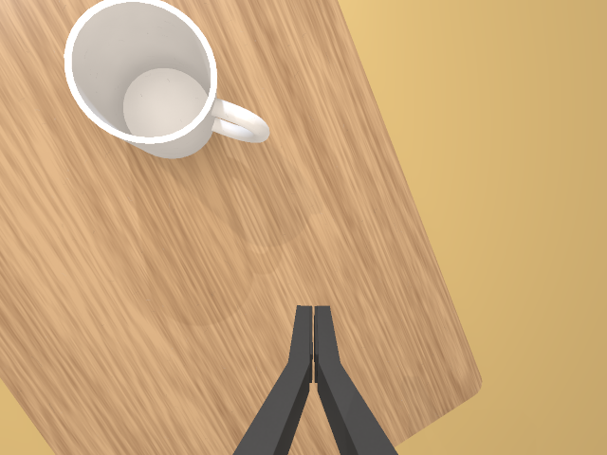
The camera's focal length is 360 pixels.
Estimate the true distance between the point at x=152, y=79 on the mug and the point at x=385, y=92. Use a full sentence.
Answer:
The 3D distance between the point at x=152, y=79 on the mug and the point at x=385, y=92 comes to 190 millimetres.
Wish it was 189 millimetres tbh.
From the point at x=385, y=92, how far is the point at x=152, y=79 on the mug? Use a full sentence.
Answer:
The 3D distance between the point at x=152, y=79 on the mug and the point at x=385, y=92 comes to 190 millimetres.
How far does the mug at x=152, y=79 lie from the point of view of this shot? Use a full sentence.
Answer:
The distance between the lens and the mug at x=152, y=79 is 267 millimetres.
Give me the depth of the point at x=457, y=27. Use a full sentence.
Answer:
The point at x=457, y=27 has a depth from the camera of 326 millimetres.
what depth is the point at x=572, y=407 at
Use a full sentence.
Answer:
The camera is separated from the point at x=572, y=407 by 412 millimetres.
